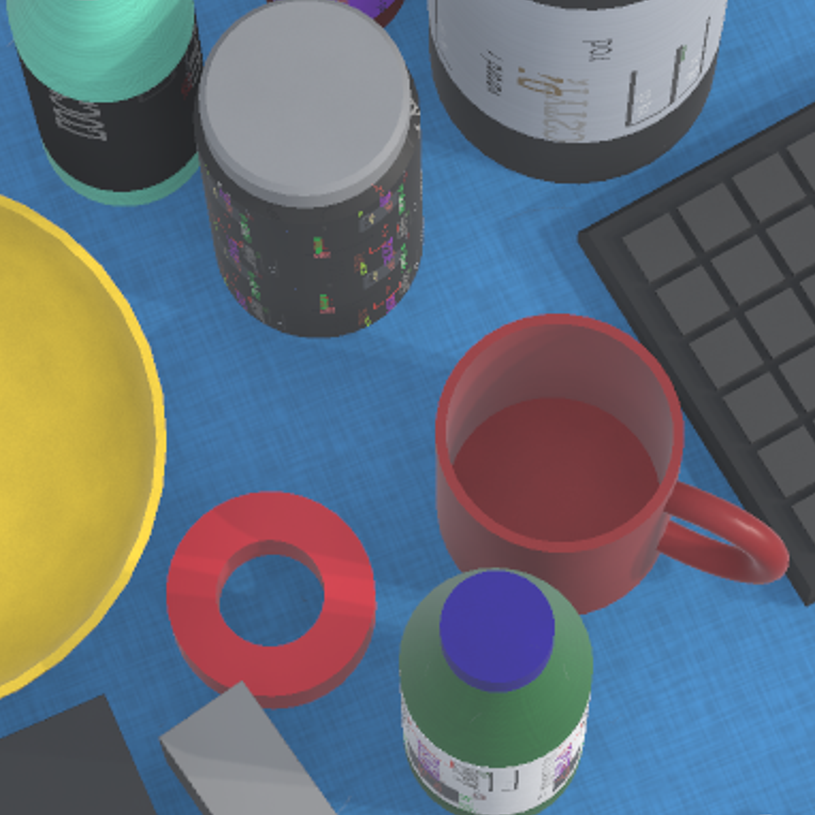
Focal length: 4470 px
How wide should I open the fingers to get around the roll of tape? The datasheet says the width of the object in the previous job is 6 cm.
6 cm

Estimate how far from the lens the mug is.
133 cm

